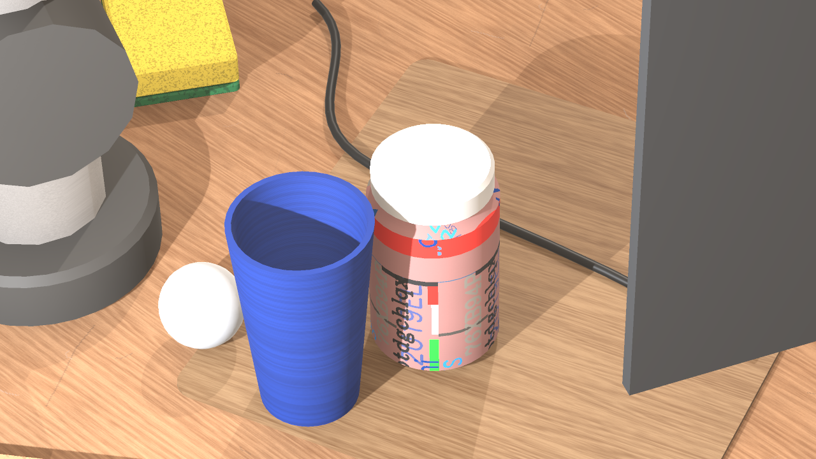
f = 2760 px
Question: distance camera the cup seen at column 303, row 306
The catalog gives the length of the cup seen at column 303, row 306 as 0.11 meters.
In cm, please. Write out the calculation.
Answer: True size = 11.0 cm, as given
Edge pixels: (281, 420), (304, 171)
Size in the image = √((304 − 281)² + (420 − 171)²) = 250 px
Distance from the camera = focal length × true size / size in the image = 2760 × 11.0 / 250 = 121.4 cm
